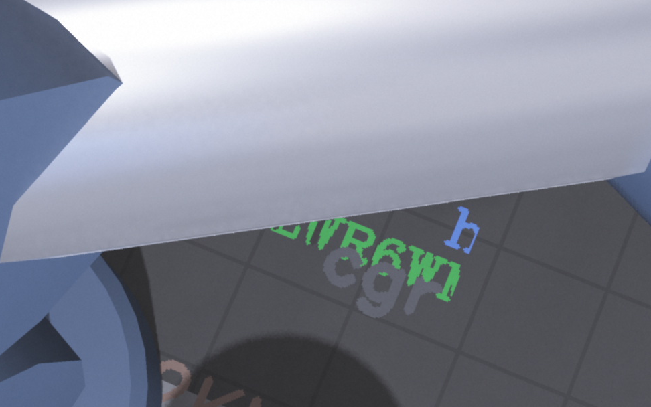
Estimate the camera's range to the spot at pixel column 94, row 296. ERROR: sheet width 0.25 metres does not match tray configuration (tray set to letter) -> 0.374 metres
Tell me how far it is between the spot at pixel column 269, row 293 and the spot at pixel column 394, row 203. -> 0.217 metres
